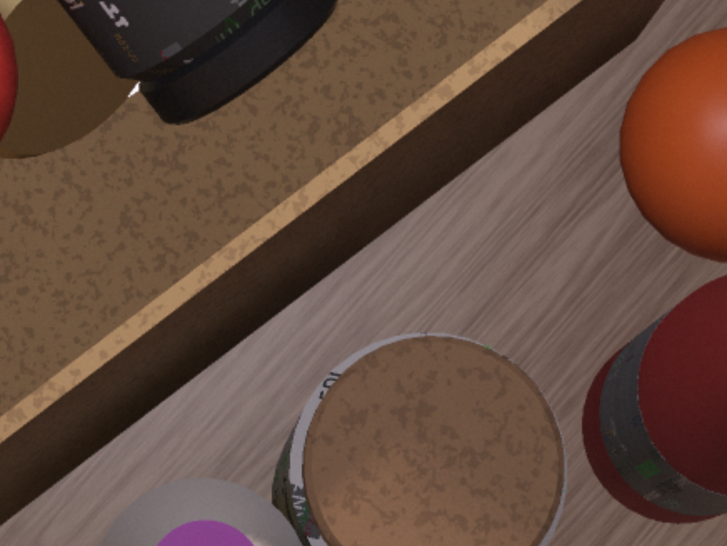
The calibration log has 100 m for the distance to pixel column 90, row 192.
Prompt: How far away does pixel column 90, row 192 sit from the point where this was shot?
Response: Roughly 103 centimeters. The 100 m figure must have the wrong number or unit.

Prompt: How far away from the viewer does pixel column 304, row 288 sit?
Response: Around 101 centimeters

